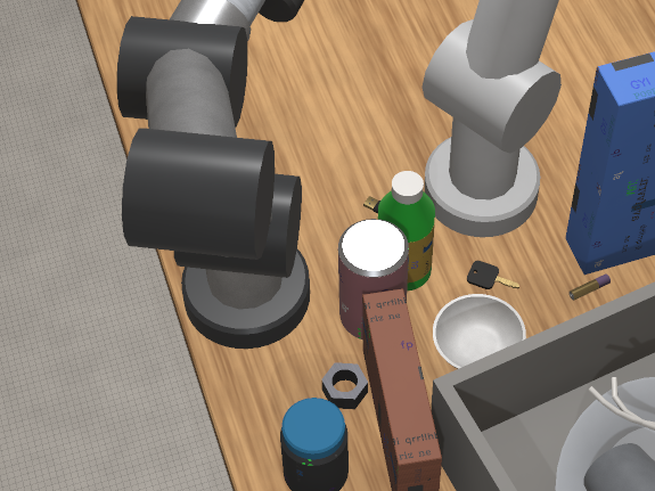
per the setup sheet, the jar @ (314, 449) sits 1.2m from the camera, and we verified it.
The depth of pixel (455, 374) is 1.21m.
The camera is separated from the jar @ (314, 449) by 1.2m.
